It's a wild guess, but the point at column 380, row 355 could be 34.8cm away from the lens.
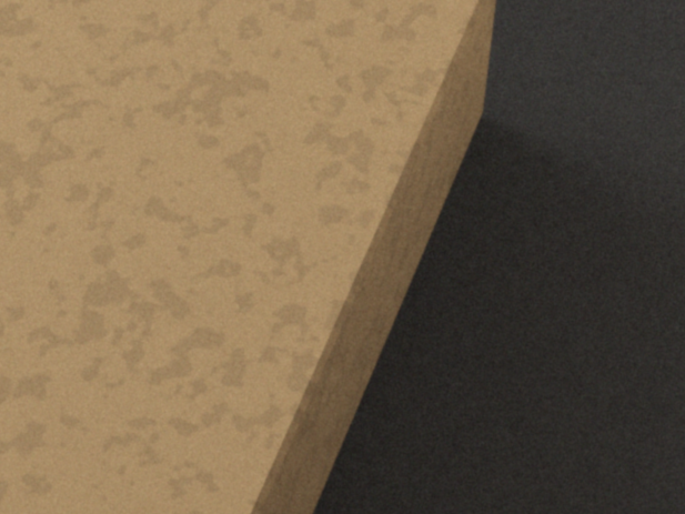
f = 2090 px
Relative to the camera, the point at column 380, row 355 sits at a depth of 29.2cm.
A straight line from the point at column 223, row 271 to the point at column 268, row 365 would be 1.5cm long.
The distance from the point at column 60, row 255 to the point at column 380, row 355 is 5.3cm.
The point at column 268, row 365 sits 25.2cm from the camera.
